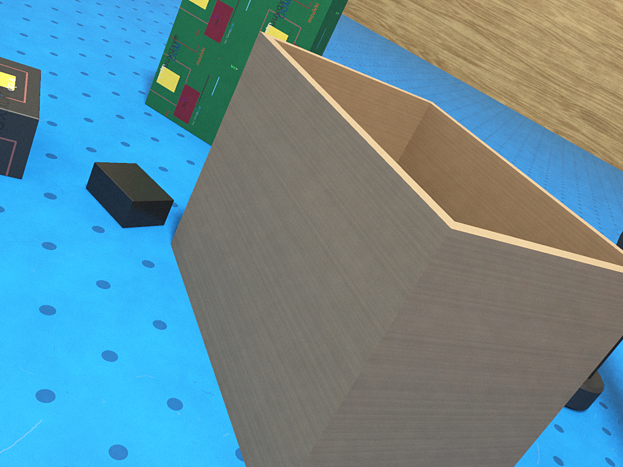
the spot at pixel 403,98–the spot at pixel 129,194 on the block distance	27.6 cm
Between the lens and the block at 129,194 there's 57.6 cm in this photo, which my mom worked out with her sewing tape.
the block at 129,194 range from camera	57.6 cm
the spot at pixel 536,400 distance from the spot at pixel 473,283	15.1 cm
